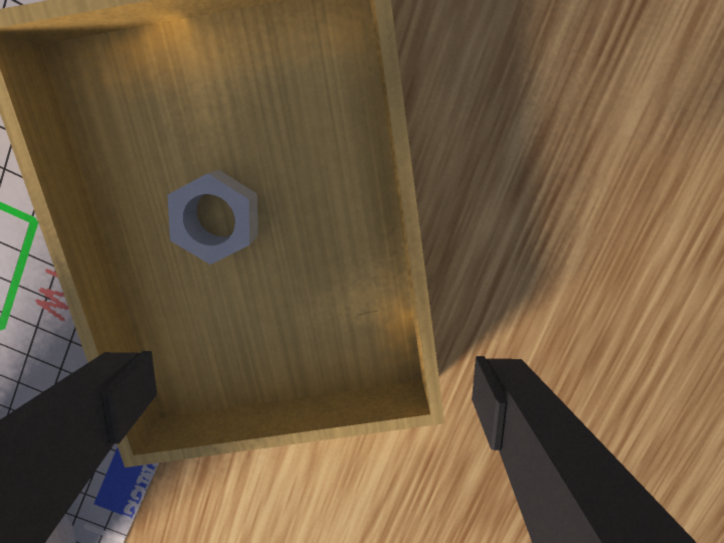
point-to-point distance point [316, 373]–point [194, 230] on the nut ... 2 inches
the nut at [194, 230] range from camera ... 5 inches
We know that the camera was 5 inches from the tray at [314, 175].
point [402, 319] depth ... 5 inches
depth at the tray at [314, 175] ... 5 inches
